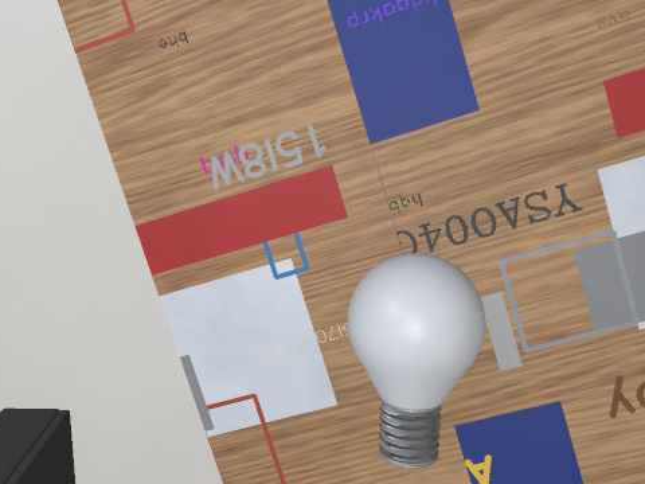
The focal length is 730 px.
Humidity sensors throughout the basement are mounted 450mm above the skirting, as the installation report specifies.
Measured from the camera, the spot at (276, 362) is 340mm away.
